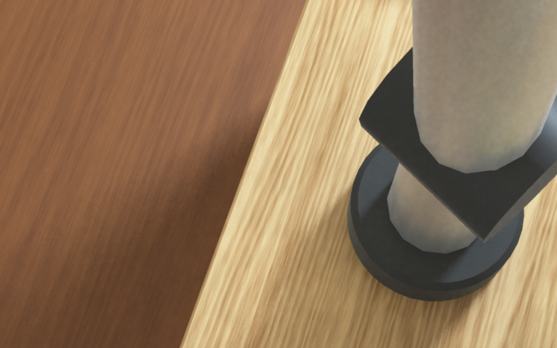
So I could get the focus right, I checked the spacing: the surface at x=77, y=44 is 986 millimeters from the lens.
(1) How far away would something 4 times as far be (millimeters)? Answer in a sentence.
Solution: That would be 3944 millimeters.
